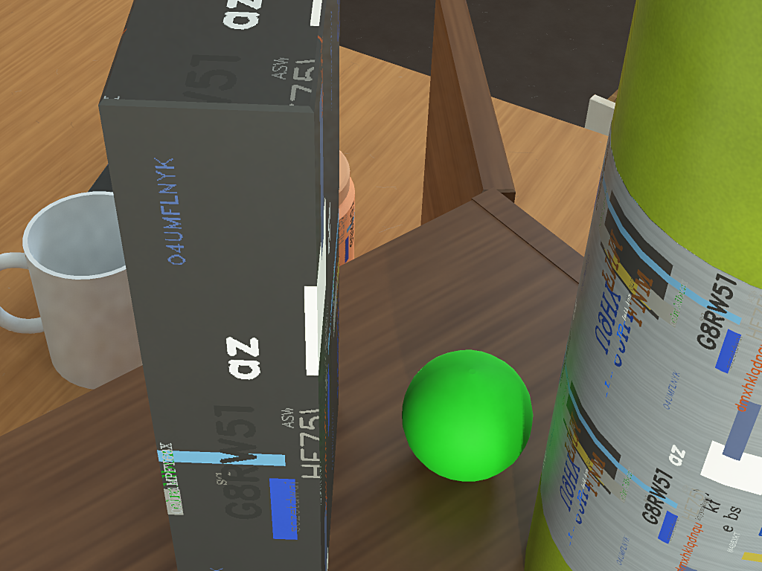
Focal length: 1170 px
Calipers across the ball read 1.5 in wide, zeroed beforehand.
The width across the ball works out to 1.5 in.
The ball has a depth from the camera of 13.1 in.
